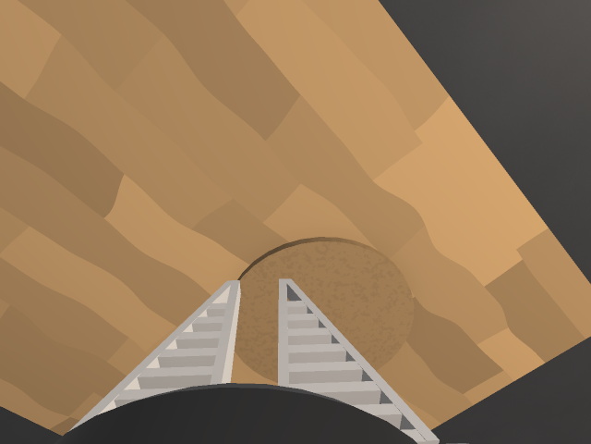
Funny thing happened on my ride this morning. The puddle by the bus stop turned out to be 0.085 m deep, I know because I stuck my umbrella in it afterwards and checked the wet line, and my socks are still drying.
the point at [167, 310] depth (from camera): 0.193 m
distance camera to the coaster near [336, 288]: 0.187 m
